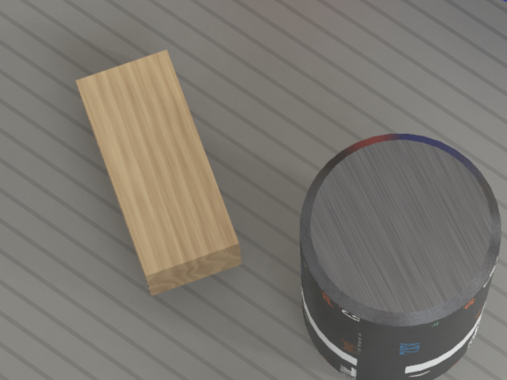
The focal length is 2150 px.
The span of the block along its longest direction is 9.3cm.
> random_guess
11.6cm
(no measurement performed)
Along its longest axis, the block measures 9.3cm.
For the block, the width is 3.9cm.
